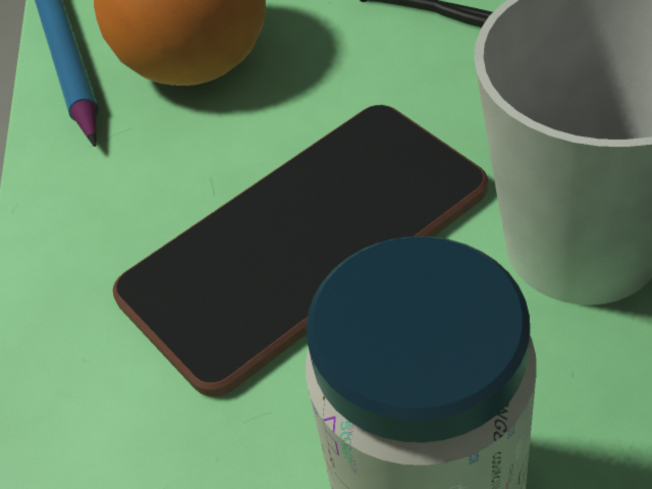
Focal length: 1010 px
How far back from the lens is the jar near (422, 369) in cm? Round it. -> 24
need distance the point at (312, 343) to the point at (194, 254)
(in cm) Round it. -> 16
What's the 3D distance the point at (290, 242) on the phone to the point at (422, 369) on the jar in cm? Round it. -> 17
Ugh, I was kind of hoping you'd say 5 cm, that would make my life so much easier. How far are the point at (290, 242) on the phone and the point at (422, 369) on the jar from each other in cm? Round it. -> 17
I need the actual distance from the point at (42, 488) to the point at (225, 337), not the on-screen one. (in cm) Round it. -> 8
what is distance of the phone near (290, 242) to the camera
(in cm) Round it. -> 41
